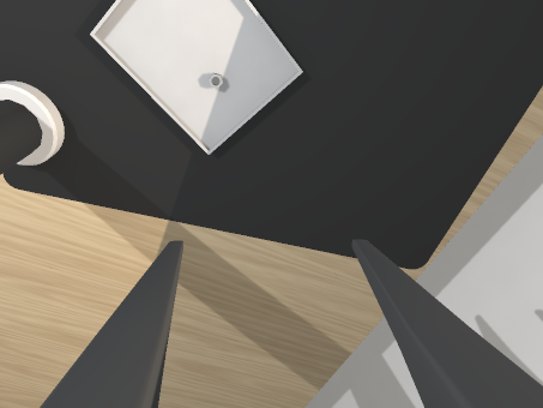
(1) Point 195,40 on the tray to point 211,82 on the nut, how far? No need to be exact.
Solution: 4 cm
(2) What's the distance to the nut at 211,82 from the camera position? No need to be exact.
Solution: 35 cm
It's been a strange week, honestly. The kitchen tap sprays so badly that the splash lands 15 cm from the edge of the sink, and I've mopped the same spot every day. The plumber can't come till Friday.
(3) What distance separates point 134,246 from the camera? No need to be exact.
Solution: 45 cm
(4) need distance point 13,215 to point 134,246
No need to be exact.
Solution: 16 cm
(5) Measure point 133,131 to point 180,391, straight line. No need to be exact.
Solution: 49 cm
